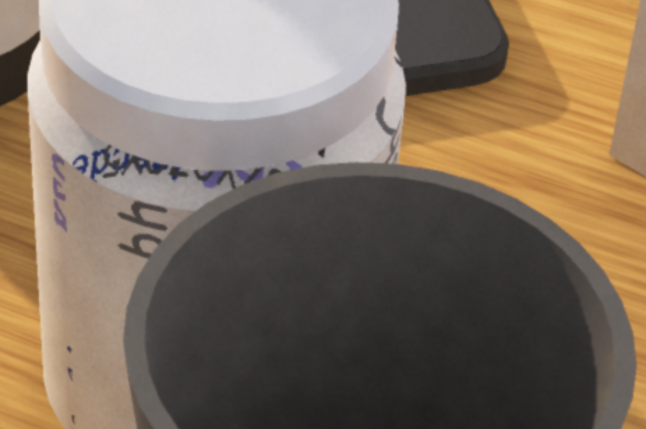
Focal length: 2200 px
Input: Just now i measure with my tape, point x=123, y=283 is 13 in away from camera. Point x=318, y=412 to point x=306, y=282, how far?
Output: 1 in
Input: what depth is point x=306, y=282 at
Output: 11.9 in
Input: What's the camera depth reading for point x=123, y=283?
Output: 13 in
